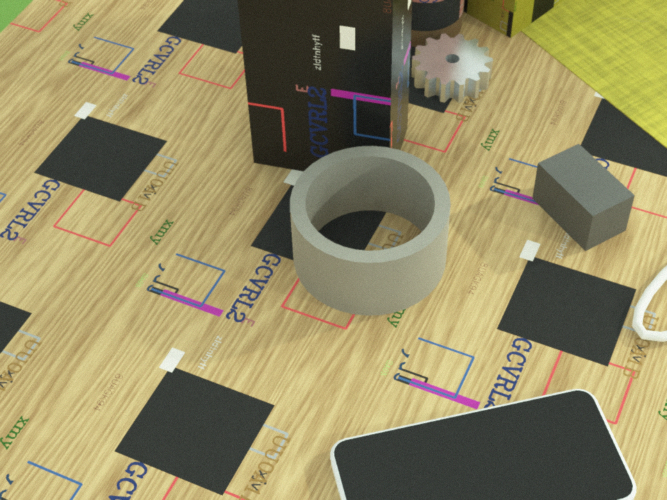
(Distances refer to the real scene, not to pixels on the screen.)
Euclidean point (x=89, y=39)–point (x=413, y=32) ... 23.9 cm.
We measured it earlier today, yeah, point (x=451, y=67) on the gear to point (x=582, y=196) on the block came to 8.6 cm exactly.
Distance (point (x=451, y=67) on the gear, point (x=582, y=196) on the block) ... 8.6 cm.
